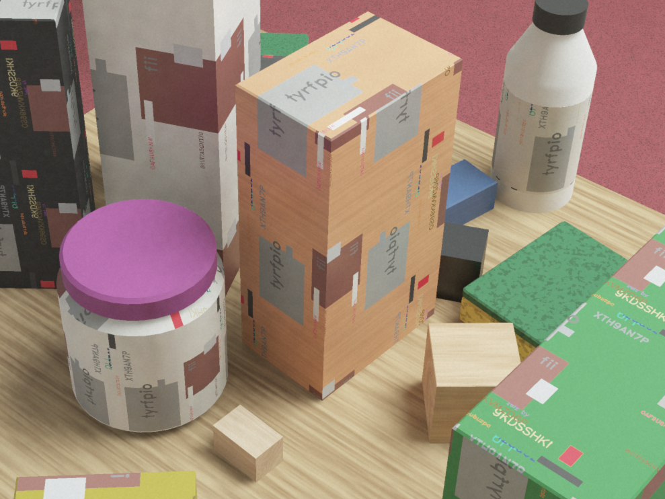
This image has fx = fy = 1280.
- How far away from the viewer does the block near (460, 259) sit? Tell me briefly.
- Maybe 715 mm.
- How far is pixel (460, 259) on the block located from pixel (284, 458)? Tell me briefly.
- roughly 154 mm
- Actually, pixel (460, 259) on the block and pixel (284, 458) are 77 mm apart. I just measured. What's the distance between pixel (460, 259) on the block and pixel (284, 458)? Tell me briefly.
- Straight line: 77 mm.
